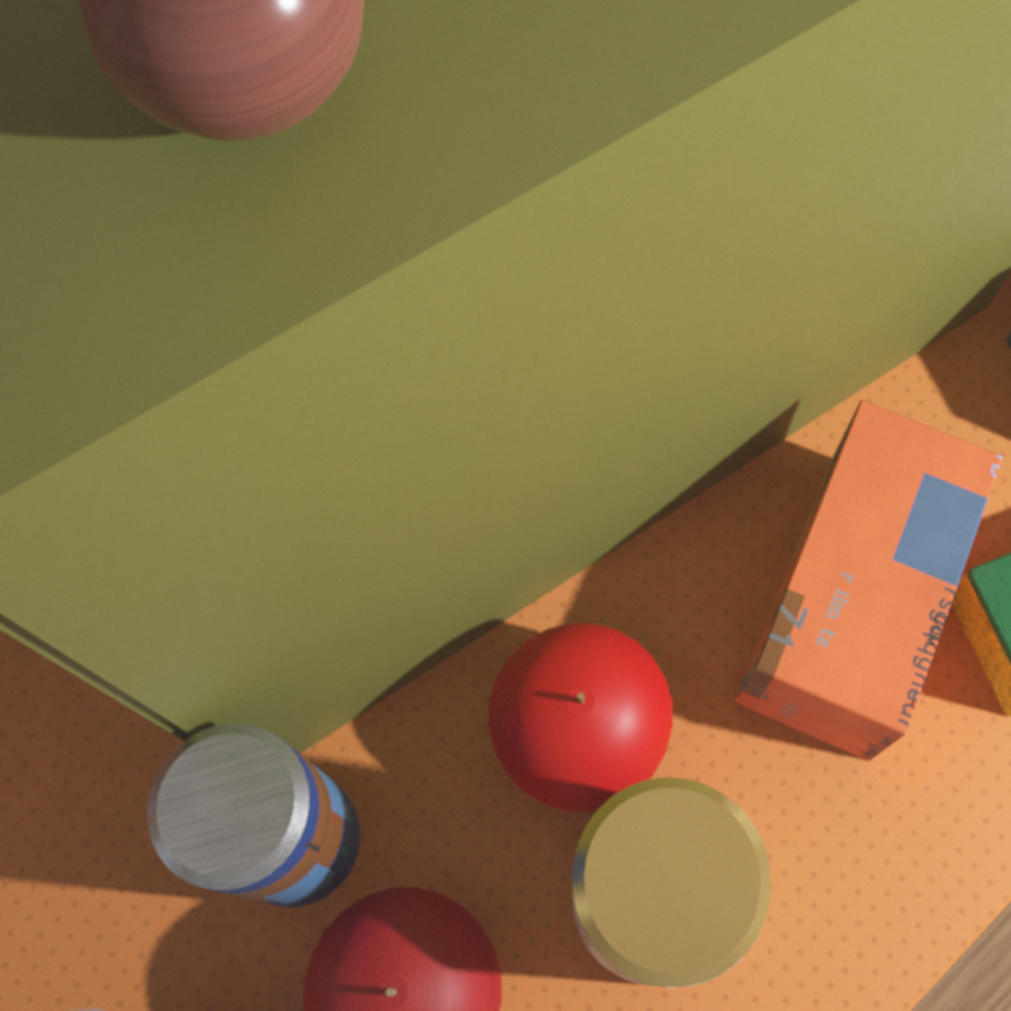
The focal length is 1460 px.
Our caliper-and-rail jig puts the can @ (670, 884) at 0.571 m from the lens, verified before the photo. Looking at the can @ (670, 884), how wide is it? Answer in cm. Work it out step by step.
Depth ≈ 57.1 cm (given)
Opposite edges: (572, 882), (770, 882)
Size in pixels = 770 - 572 = 198 px
Actual size = depth * size in pixels / focal length = 57.1 * 198 / 1460 = 7.7 cm
